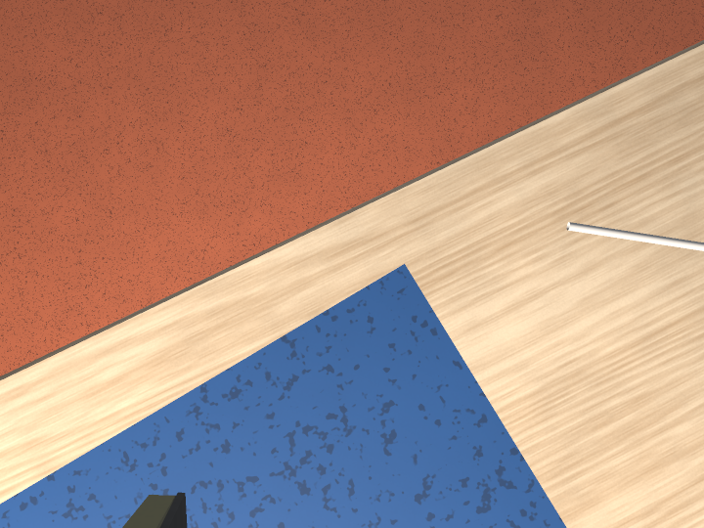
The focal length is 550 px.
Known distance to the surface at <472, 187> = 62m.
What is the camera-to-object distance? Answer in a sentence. Roughly 0.228m. The 62m figure must have the wrong number or unit.
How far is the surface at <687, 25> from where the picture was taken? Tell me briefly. Somewhere near 0.985m.
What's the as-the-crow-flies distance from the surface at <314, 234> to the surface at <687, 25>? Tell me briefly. Roughly 1.066m.
